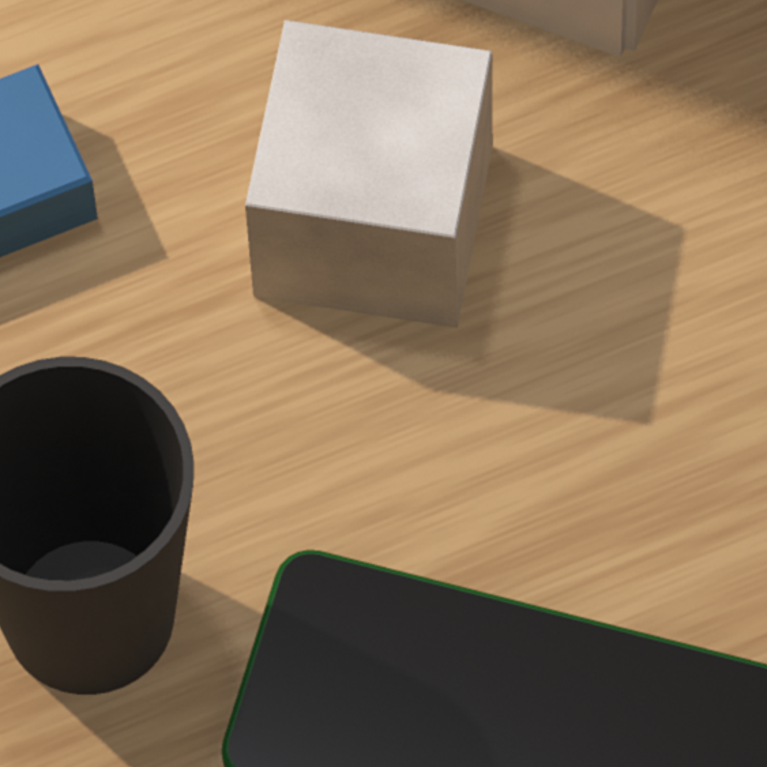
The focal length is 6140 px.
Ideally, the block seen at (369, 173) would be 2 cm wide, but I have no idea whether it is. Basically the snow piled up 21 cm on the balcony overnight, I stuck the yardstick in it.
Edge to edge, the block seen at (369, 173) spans 7 cm.
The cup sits 178 cm from the camera.
